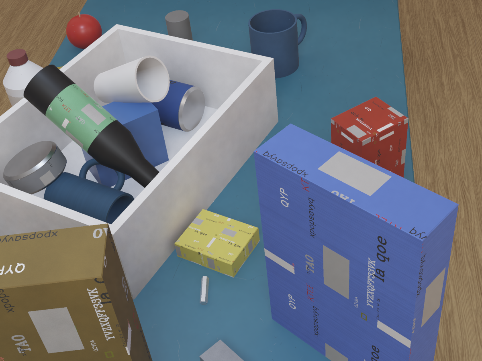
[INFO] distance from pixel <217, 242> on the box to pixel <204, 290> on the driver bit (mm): 68
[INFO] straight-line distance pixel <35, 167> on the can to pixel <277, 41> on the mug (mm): 466
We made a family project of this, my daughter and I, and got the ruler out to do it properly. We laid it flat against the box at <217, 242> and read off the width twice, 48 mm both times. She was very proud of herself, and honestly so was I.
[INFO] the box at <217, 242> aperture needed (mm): 48
